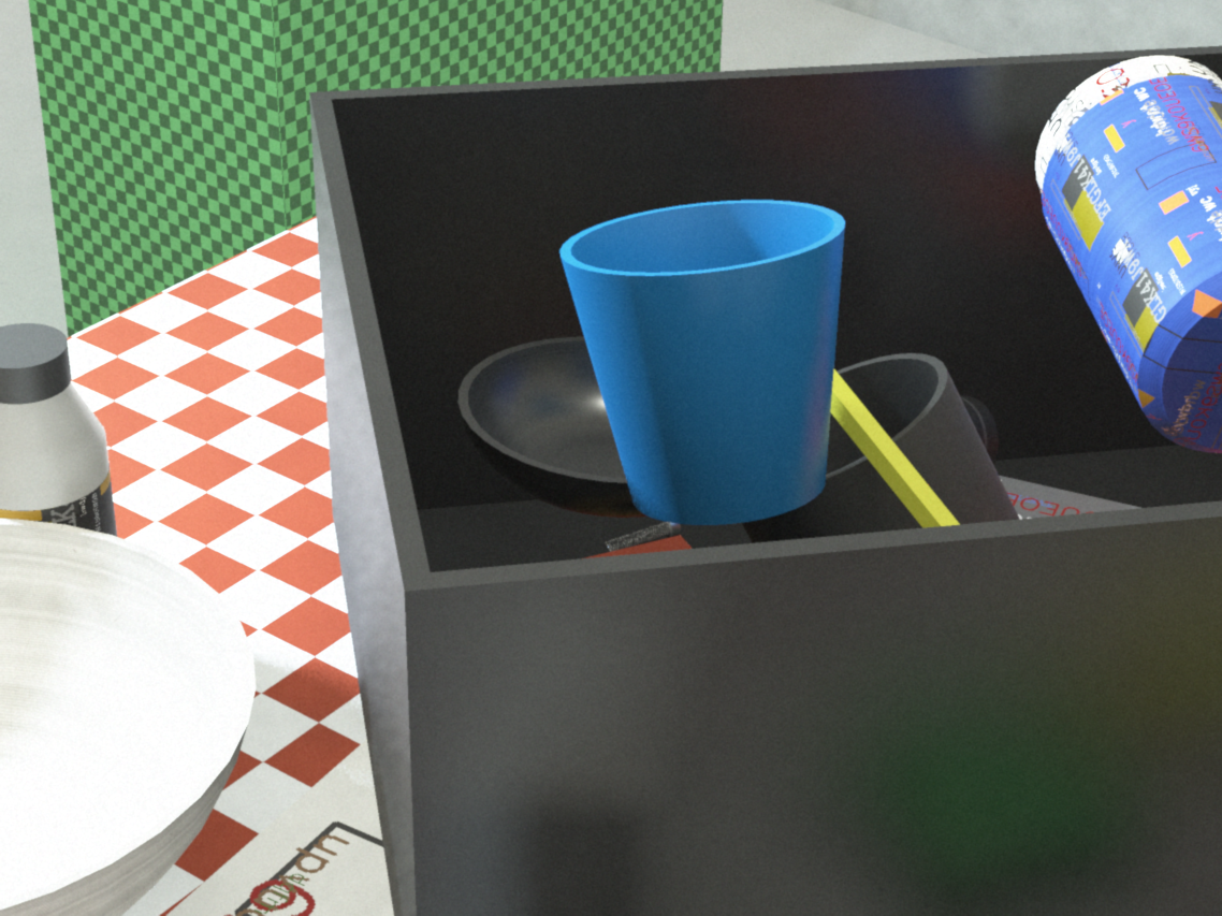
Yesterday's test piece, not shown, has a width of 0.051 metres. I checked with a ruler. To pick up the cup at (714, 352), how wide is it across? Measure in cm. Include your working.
Distance from the camera ~ 65.4 cm
Opposite edges: (596, 375), (834, 351)
Size in pixels = sqrt((834 - 596)**2 + (375 - 351)**2) = 239 px
Focal length ~ 2380 px
Real size = distance from the camera * size in pixels / focal length = 65.4 * 239 / 2380 = 6.6 cm
